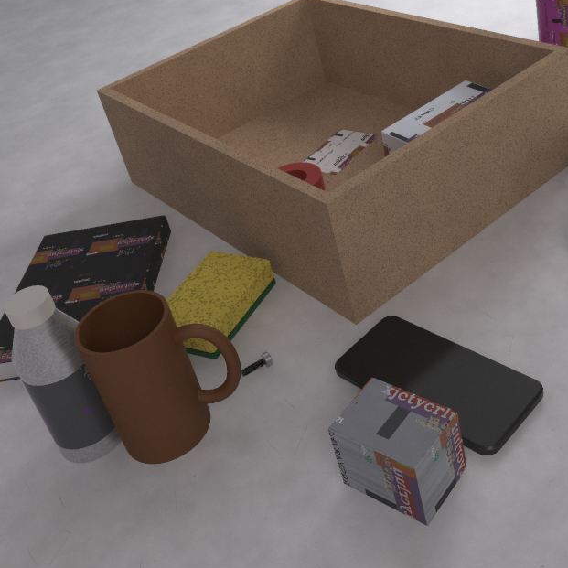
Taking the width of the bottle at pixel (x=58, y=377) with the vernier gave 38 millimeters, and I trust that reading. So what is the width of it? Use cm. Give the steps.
Real size ≈ 3.8 cm, as given
There's nothing to calculate: the width is 3.8 cm.
